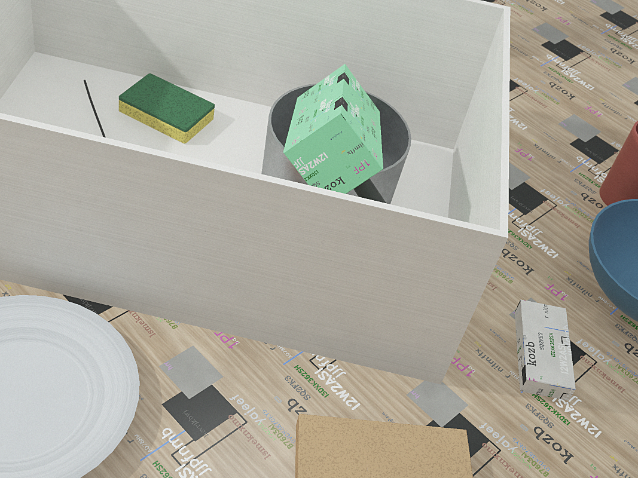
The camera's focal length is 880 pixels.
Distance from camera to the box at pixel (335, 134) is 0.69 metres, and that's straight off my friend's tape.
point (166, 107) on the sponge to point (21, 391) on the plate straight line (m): 0.349
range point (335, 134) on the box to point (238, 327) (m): 0.179
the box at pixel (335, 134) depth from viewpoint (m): 0.69
